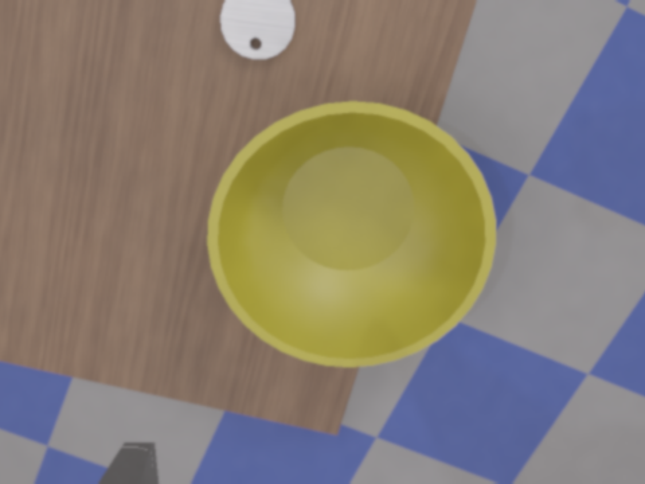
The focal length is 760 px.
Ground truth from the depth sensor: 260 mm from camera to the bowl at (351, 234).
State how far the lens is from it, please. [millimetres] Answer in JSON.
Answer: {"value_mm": 260}
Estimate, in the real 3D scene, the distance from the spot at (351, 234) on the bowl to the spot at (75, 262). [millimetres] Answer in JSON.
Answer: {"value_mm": 98}
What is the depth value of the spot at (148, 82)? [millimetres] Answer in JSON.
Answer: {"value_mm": 244}
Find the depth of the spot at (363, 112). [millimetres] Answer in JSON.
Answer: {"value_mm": 215}
